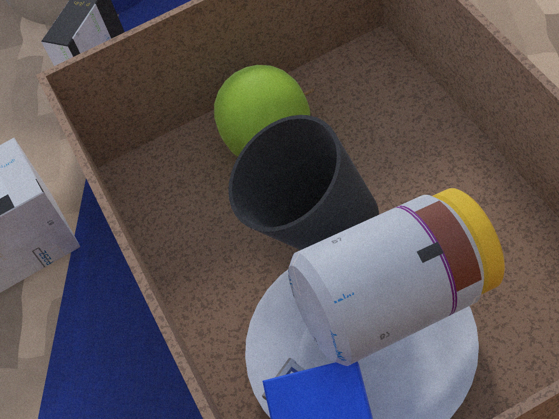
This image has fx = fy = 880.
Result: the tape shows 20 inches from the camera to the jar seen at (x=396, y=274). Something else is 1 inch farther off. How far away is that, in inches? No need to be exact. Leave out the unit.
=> 21
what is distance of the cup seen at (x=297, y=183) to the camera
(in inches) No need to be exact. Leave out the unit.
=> 25
